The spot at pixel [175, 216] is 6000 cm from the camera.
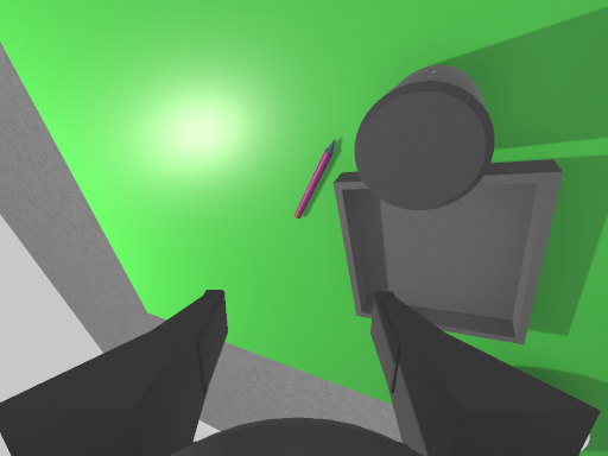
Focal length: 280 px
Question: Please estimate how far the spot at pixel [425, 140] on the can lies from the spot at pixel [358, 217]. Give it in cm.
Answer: About 17.2 cm

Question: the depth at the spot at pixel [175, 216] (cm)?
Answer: 6000 cm can't be right. It looks like about 46.7 cm.

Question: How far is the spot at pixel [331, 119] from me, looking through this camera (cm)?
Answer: About 28 cm

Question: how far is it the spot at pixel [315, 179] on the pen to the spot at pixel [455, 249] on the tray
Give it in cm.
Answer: About 16.4 cm

